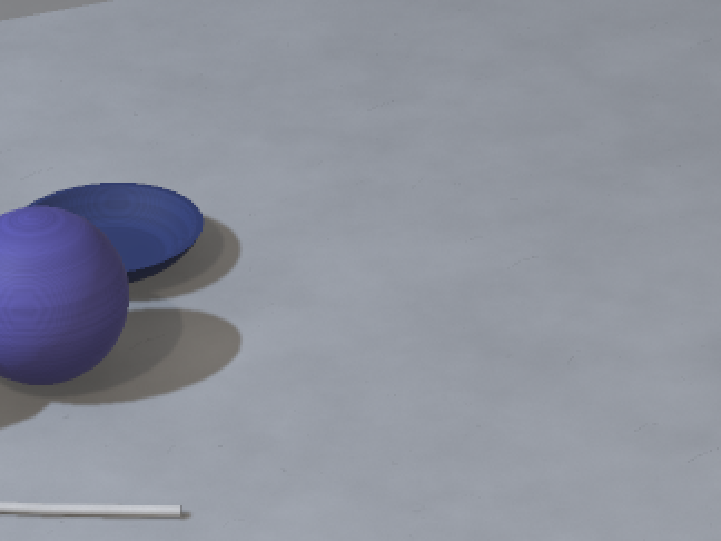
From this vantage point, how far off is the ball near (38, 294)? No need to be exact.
117 cm.
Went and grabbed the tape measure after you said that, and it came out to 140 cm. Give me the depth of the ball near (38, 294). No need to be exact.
140 cm.
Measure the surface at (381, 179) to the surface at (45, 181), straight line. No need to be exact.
19 cm.
